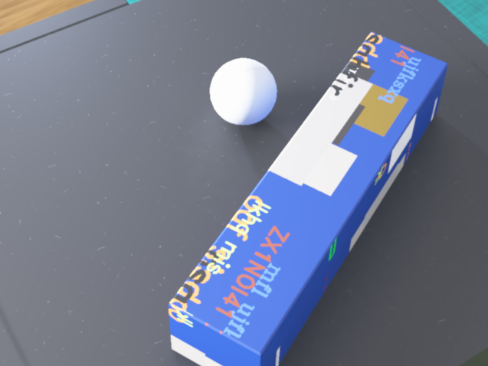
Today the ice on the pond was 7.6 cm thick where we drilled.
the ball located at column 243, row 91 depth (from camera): 50 cm
